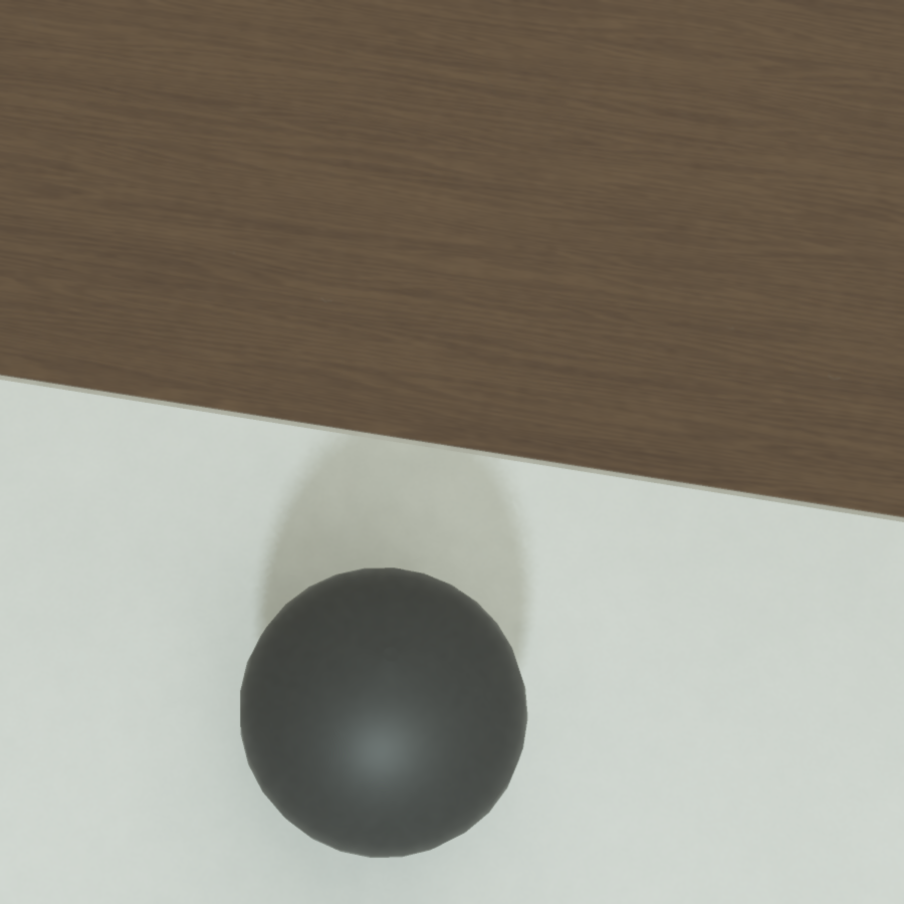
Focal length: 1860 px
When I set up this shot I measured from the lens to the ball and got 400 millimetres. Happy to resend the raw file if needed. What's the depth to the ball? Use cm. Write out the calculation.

Distance = 40.0 cm (from the question)
Answer: 40.0 cm
